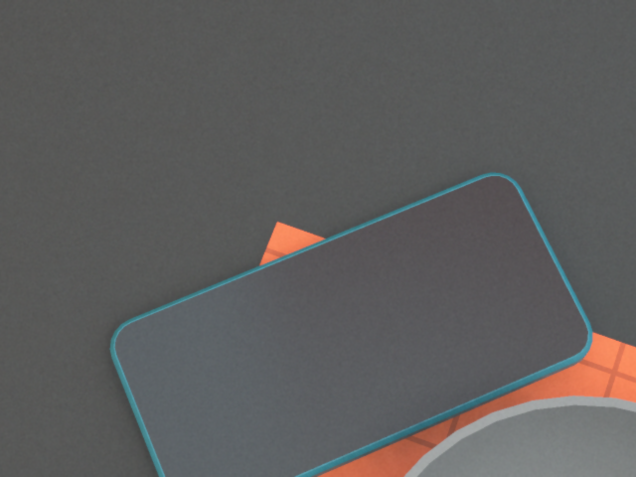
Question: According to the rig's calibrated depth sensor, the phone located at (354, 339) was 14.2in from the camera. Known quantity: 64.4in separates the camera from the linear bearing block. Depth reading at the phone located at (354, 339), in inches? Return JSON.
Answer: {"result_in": 14.2}

